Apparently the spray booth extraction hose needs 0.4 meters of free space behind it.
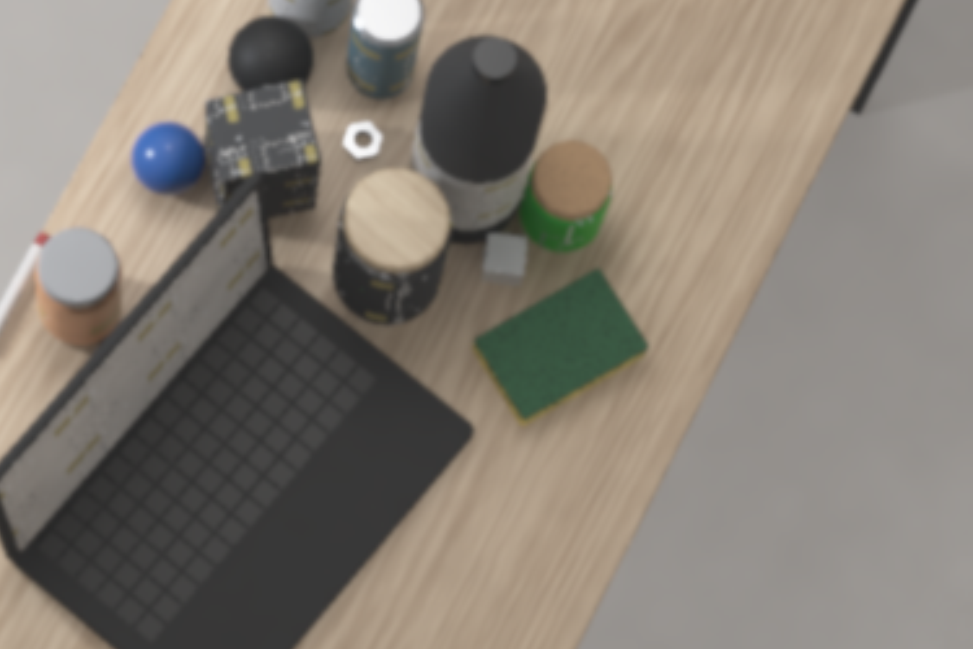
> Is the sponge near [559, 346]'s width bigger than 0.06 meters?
Yes.
